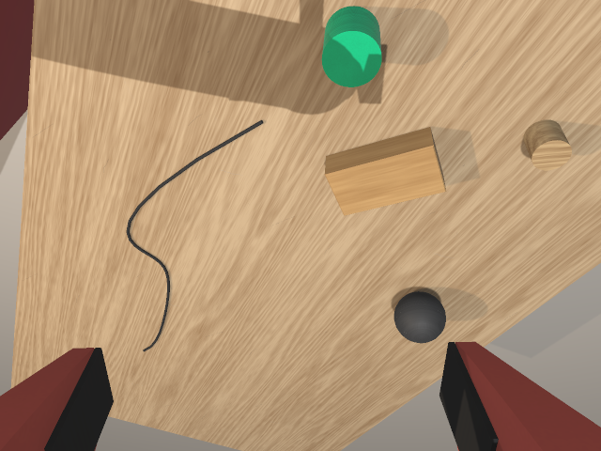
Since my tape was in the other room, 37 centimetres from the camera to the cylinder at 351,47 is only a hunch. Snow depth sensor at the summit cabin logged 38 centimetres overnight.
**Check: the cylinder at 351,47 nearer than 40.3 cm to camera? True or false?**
true

